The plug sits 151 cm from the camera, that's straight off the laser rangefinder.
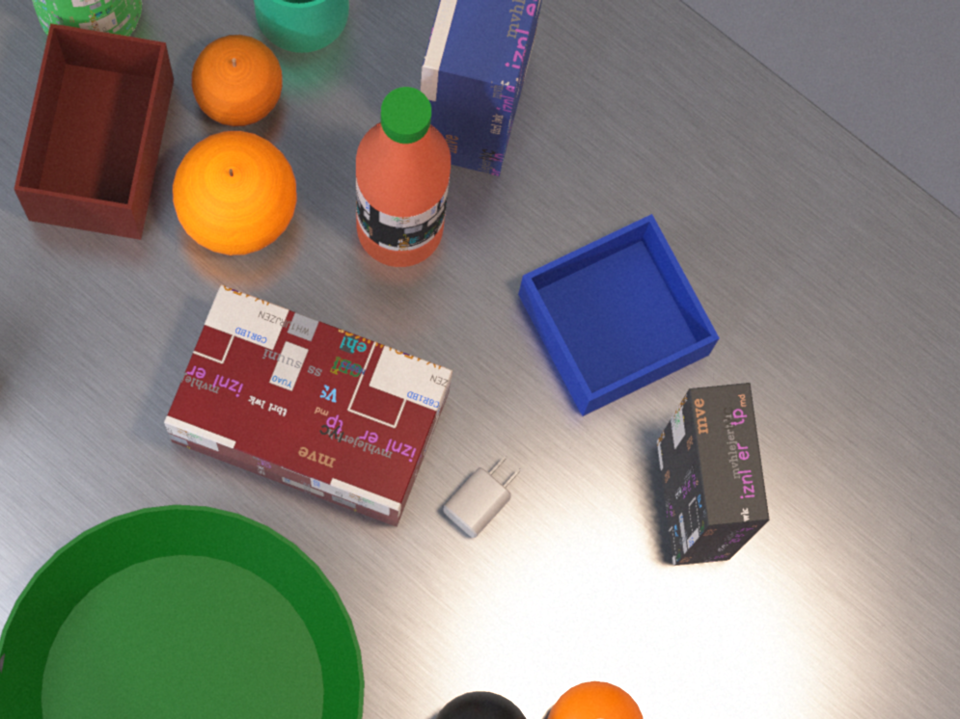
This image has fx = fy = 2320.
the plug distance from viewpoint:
151 cm.
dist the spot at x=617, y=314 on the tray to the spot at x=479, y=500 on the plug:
16 cm.
